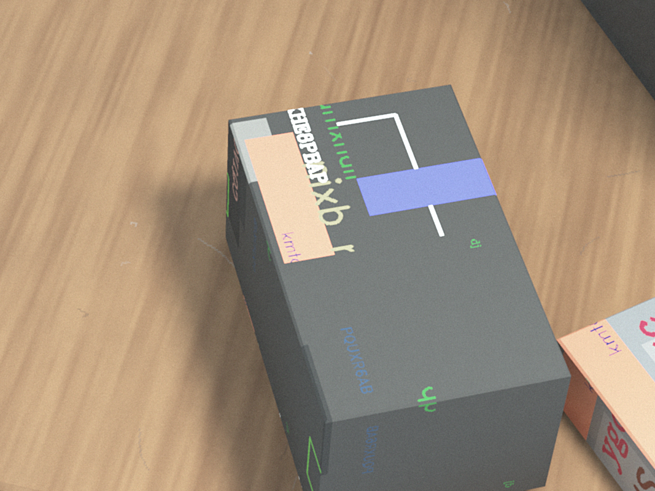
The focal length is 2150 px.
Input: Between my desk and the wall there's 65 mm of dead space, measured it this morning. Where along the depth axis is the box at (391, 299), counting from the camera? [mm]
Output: around 683 mm
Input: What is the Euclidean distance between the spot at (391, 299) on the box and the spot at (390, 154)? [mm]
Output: around 61 mm
